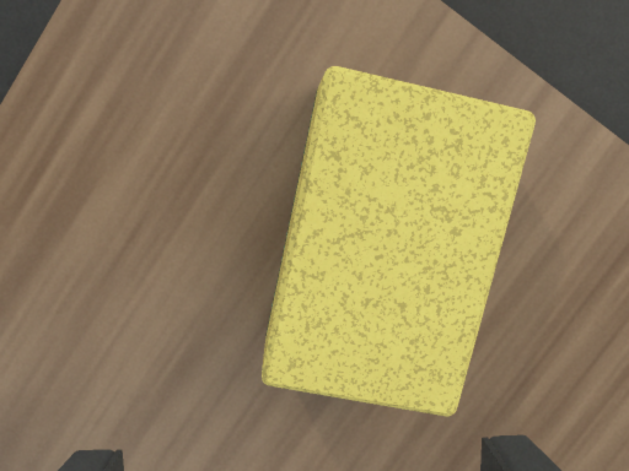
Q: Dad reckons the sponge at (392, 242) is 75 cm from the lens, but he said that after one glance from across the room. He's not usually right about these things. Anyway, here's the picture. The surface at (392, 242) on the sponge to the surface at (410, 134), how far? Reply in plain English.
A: Roughly 3.3 cm in a straight line.
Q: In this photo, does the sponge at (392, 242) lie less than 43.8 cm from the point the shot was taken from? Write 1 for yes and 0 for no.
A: 1
